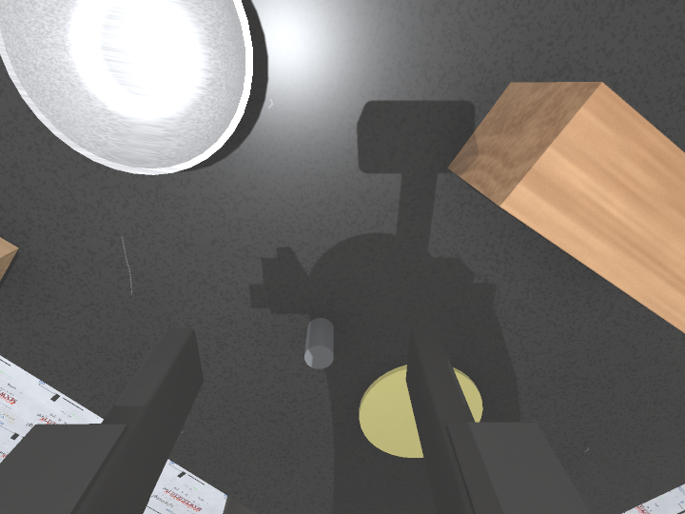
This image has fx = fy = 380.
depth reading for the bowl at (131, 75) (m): 0.185
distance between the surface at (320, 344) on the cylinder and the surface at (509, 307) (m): 0.126
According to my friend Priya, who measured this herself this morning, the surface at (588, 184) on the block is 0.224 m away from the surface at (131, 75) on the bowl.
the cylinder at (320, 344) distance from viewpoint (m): 0.243
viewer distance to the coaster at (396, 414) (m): 0.303
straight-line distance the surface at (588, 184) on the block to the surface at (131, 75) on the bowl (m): 0.224
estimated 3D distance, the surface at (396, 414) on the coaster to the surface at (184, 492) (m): 1.675
